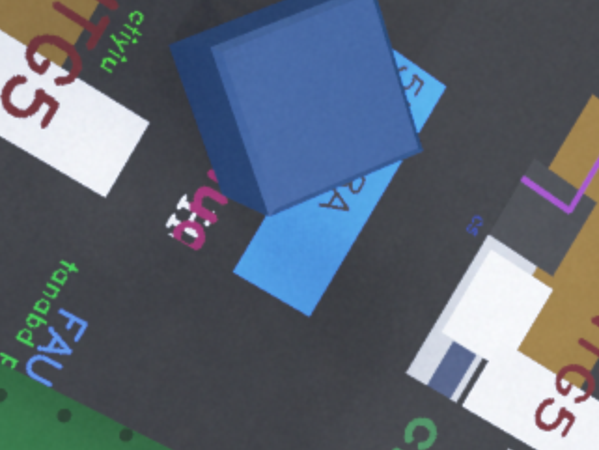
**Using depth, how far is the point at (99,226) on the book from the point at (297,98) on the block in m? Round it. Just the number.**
0.06

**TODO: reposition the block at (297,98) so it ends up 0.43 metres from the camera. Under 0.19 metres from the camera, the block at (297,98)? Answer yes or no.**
no

